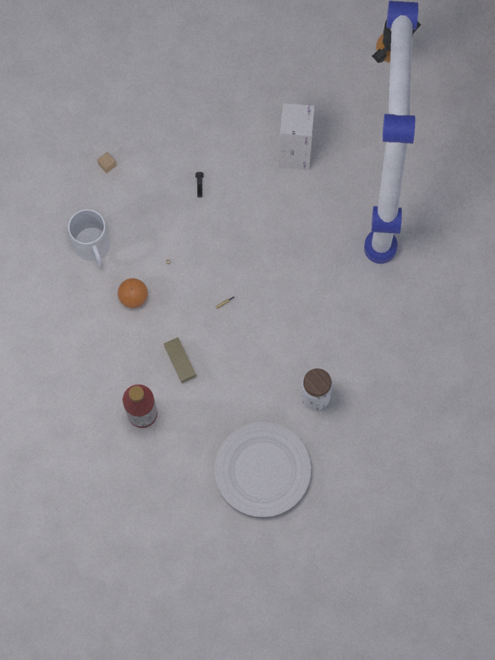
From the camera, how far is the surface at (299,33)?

3.73 metres

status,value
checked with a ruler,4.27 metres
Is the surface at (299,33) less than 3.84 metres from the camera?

Nope

